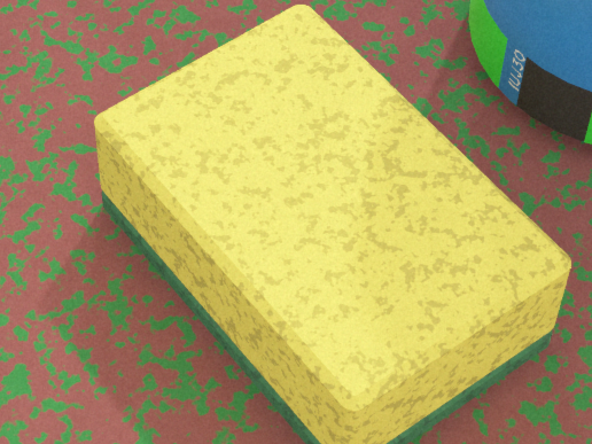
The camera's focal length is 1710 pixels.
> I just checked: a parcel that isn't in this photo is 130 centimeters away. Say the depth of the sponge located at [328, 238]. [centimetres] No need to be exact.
Approximately 34 centimeters
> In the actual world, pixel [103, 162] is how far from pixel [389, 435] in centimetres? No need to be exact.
Approximately 8 centimeters
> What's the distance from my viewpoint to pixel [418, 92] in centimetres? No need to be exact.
Approximately 41 centimeters
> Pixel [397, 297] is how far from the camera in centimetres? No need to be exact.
Approximately 33 centimeters
